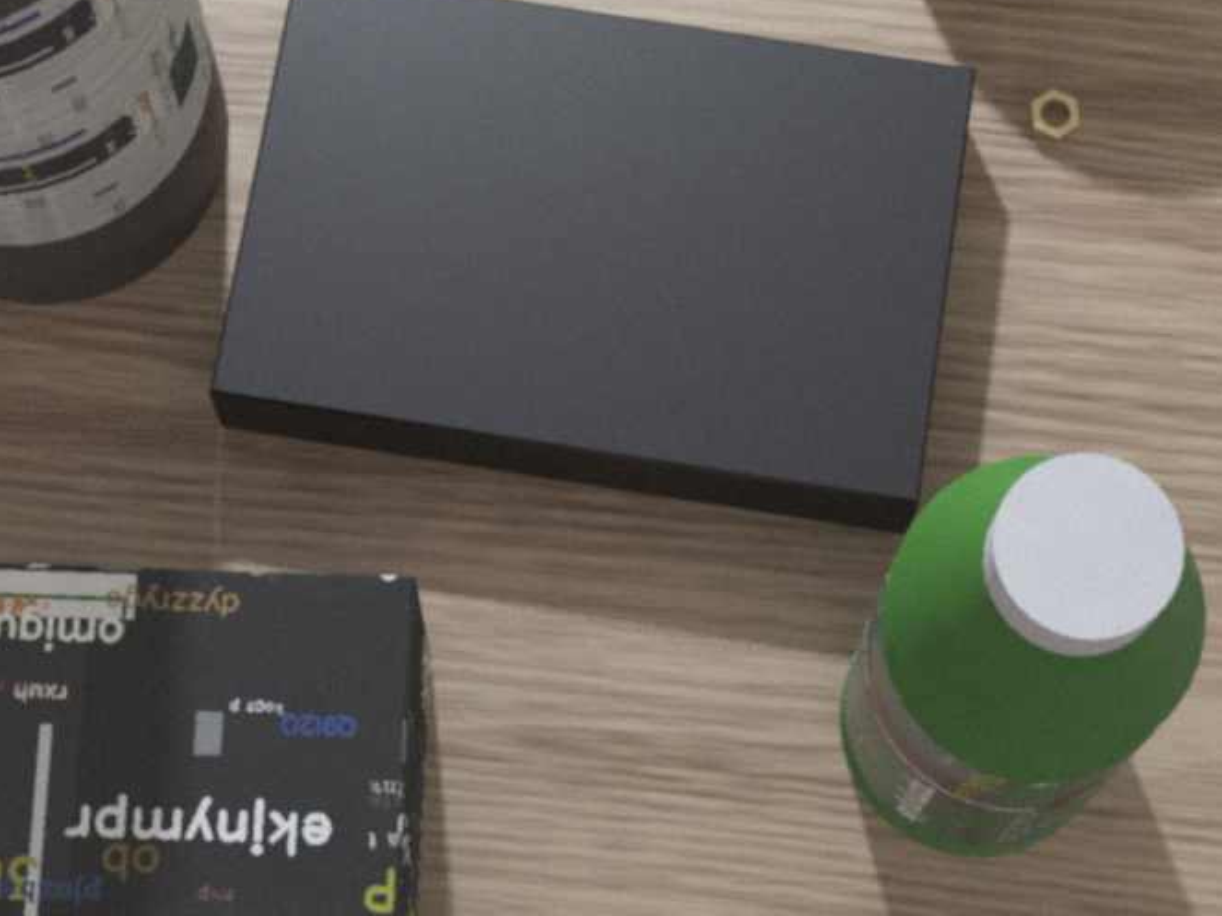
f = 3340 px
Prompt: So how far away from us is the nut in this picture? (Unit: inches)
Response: 28 inches, roughly.

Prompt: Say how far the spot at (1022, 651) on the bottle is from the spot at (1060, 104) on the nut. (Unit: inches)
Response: Around 7.8 inches.

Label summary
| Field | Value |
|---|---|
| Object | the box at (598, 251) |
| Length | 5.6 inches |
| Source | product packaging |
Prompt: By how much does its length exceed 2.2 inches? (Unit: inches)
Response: Going by the figure you gave, it's 3.4 inches.

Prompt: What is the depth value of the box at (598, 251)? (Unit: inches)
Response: Depth: 26.5 inches.

